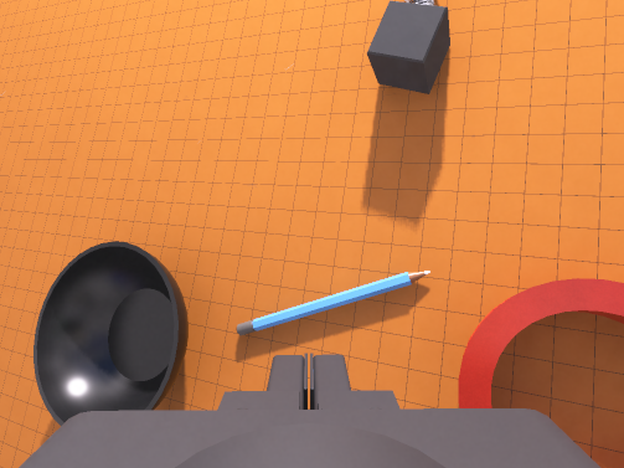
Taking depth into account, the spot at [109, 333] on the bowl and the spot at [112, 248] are 67 millimetres apart.
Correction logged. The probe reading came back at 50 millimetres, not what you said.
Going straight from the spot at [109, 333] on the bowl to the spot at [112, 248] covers 50 millimetres.
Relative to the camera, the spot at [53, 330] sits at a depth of 197 millimetres.
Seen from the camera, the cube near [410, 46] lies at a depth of 154 millimetres.
